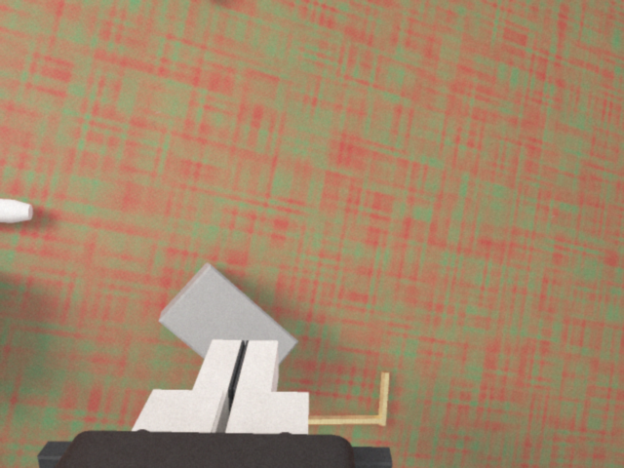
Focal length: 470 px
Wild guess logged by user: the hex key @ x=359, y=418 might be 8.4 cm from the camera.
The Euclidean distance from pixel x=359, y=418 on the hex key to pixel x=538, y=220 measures 16.4 cm.
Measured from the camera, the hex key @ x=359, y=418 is 25.5 cm away.
